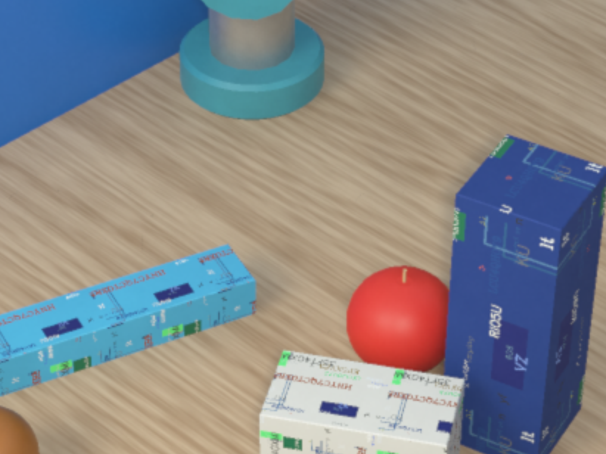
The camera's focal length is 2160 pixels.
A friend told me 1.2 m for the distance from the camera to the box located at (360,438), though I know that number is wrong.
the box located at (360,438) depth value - 1.4 m
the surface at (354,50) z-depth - 1.9 m
